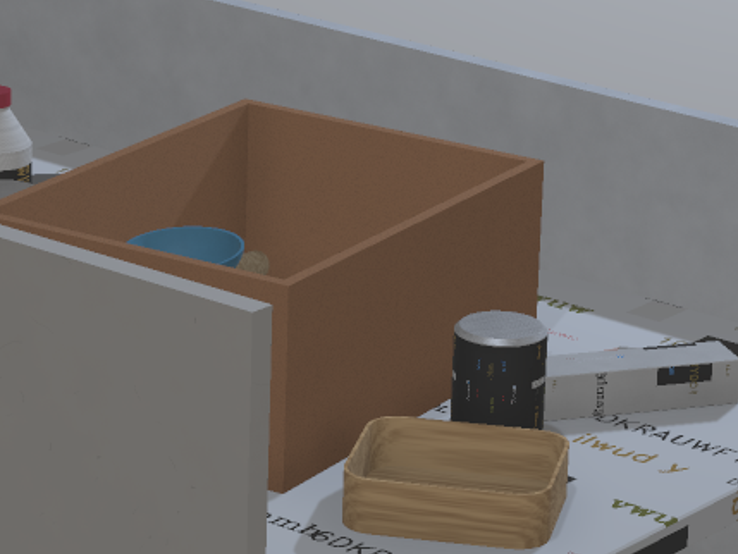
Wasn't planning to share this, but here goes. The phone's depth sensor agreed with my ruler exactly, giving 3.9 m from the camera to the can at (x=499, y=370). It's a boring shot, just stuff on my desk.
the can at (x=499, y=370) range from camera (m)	3.9
